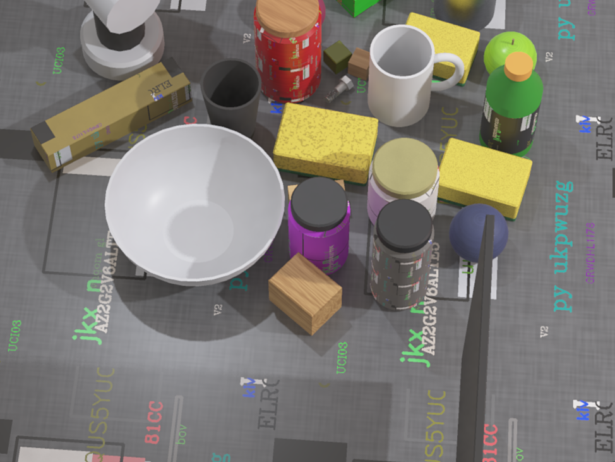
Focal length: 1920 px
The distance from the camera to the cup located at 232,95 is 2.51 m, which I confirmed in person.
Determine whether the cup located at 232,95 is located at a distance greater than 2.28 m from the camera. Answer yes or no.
yes
